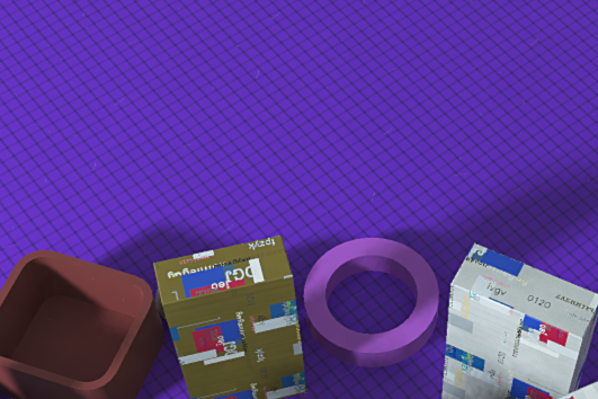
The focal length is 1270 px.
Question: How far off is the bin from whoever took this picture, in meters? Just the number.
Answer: 1.039

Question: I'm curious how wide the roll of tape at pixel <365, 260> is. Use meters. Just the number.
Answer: 0.11

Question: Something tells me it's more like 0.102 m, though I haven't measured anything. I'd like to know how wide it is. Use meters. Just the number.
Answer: 0.11

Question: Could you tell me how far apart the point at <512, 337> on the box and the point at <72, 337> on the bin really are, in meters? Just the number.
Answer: 0.384

